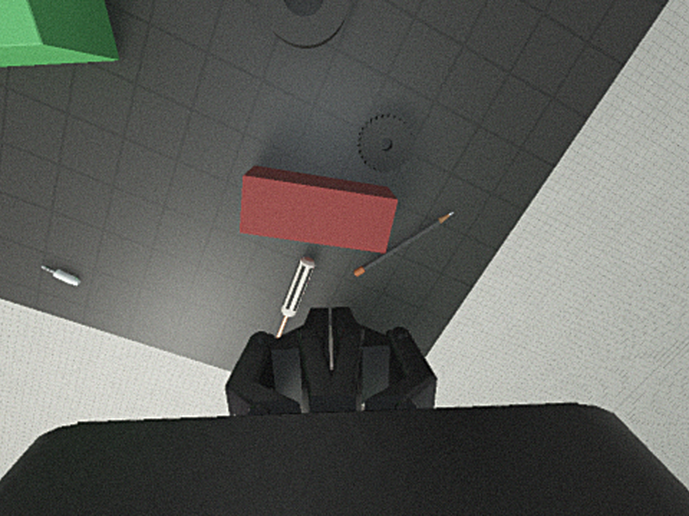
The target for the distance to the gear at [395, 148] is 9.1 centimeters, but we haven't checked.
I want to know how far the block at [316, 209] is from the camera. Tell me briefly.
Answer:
Somewhere near 29.9 centimeters.
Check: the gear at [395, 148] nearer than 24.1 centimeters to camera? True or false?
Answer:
False
